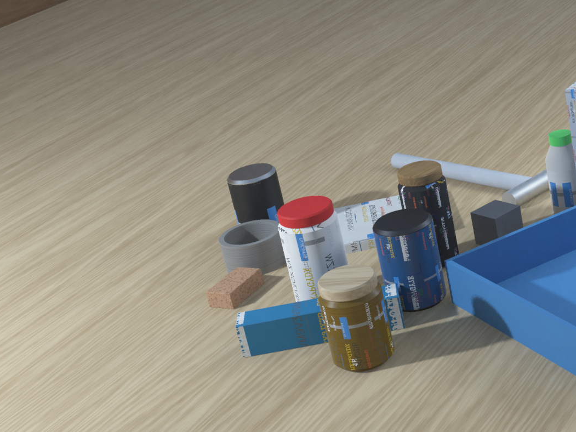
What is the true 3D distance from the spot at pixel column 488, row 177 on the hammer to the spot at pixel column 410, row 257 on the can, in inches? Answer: 14.9 inches
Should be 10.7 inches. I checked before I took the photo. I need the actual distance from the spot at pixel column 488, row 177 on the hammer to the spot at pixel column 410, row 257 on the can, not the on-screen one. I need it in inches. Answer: 10.7 inches
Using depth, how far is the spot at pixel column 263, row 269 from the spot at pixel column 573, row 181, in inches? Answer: 12.5 inches
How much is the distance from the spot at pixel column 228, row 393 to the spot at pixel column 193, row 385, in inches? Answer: 1.6 inches
